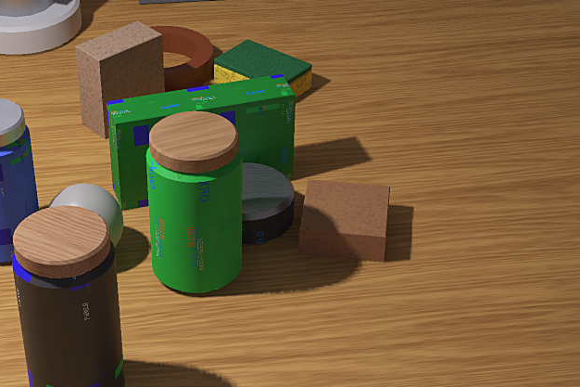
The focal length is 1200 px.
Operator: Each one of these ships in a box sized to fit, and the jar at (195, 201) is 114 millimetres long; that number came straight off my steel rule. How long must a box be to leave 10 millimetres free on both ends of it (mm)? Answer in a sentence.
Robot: That would be 134 millimetres.
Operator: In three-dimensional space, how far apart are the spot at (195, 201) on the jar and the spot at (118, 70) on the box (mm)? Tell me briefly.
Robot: 205 millimetres
